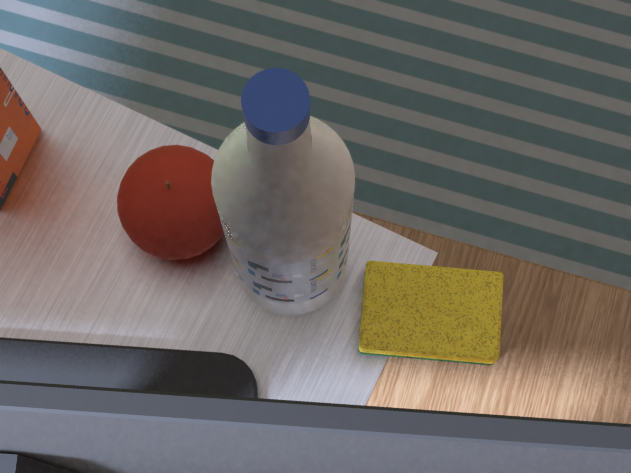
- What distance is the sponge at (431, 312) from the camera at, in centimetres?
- 77.9 cm
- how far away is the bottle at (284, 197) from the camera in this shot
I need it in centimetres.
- 59.2 cm
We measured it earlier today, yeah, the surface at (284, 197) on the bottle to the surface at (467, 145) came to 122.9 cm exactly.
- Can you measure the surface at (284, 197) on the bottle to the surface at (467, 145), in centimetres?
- 122.9 cm
